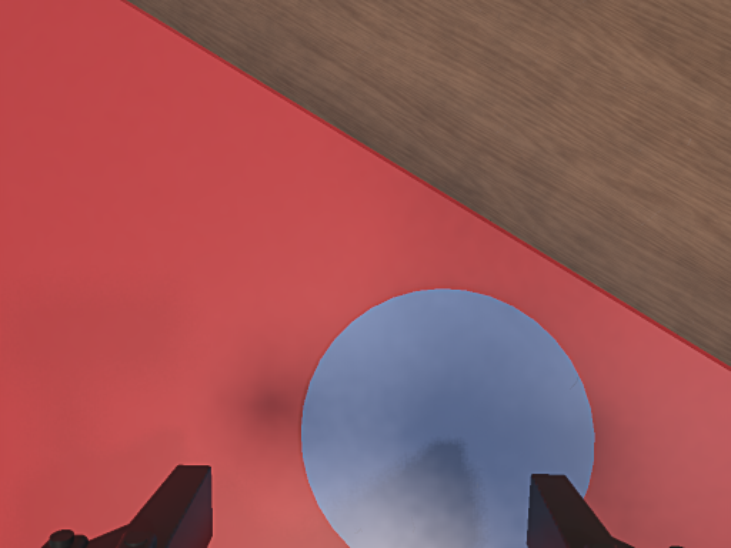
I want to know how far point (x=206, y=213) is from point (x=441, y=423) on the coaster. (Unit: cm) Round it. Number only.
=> 12
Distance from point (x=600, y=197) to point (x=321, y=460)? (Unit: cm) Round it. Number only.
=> 81
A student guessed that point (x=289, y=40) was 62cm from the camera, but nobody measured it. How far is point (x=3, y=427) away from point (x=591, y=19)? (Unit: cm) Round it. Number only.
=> 99
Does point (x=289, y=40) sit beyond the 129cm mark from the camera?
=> nope
